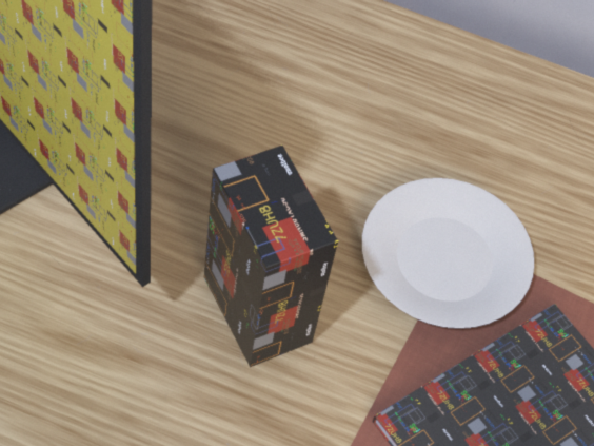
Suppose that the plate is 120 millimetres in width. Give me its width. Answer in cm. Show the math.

Real span ~ 12.0 cm (as stated)
So the width is 12.0 cm.
